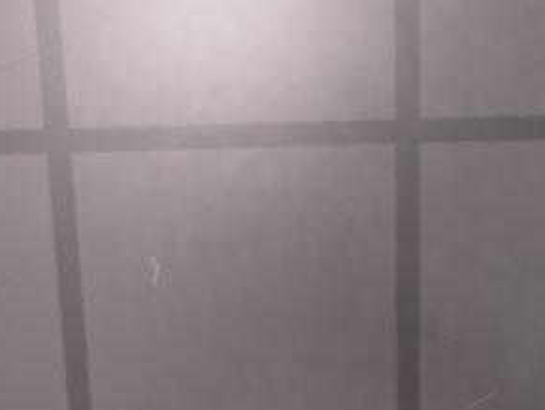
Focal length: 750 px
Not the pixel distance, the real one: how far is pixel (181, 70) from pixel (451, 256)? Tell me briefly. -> That's roughly 5.6 centimeters.
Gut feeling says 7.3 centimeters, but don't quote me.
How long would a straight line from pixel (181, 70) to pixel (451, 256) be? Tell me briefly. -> Around 5.6 centimeters, point to point.
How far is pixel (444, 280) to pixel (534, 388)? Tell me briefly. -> Roughly 2.6 centimeters.
